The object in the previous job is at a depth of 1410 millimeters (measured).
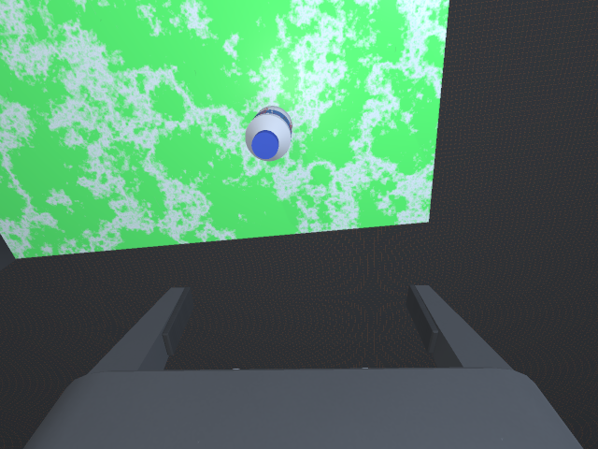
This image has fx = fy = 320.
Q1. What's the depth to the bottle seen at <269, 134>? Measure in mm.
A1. 351 millimeters

